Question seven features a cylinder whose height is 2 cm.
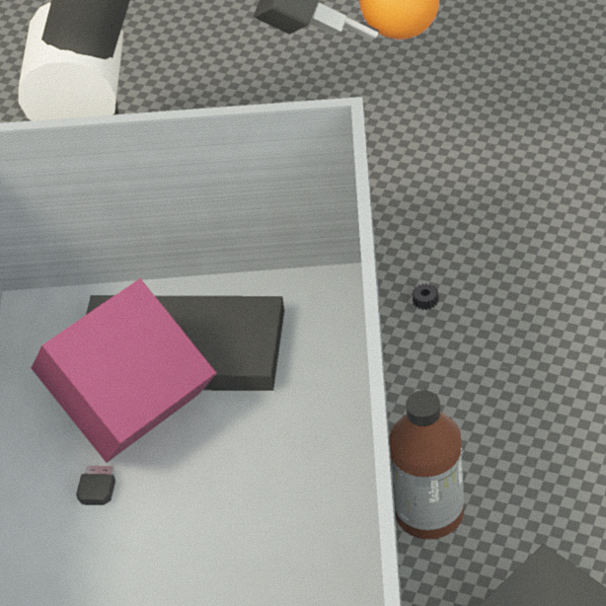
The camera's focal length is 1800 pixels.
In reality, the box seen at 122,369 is 13 cm wide.
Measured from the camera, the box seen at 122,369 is 168 cm away.
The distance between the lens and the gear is 186 cm.
